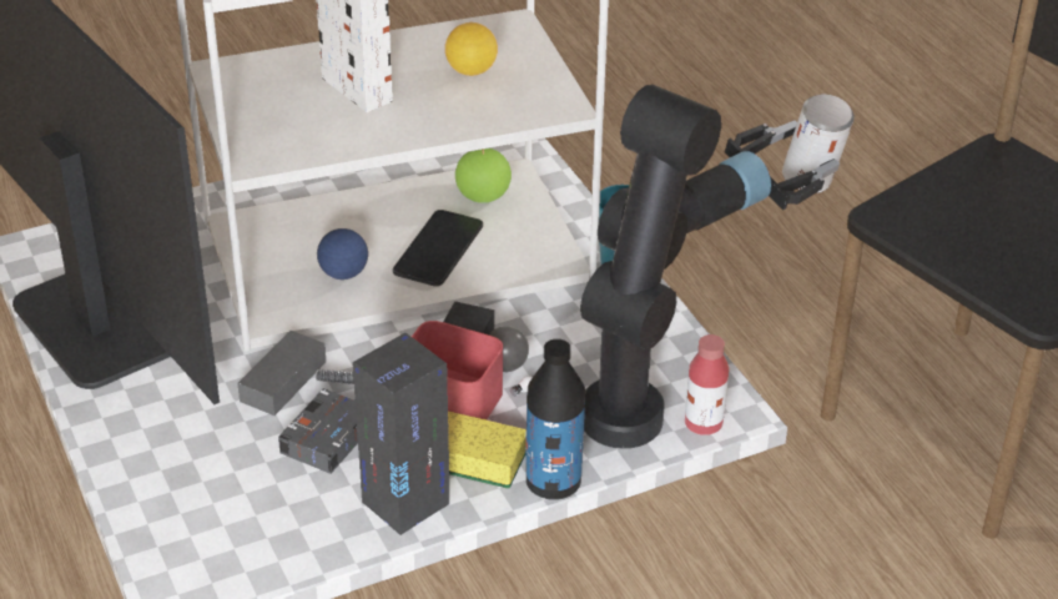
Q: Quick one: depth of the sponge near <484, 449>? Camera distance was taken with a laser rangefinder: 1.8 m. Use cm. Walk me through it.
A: Distance from the camera ≈ 180.0 cm (your figure)
So the depth is 180.0 cm.
